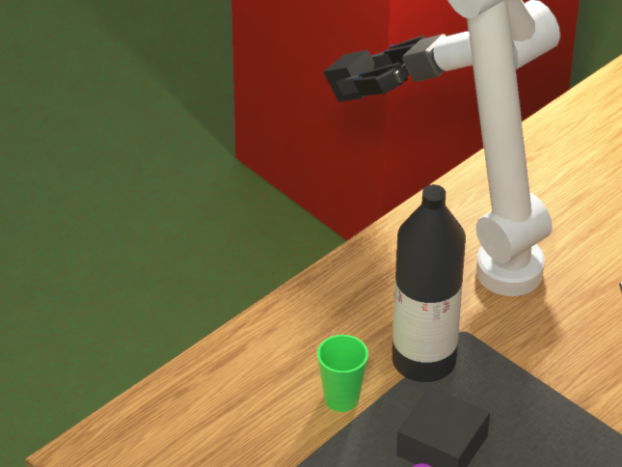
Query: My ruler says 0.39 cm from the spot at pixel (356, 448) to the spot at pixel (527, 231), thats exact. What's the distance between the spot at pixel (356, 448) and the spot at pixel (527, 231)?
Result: 0.39 cm can't be right. It looks like about 0.39 metres.
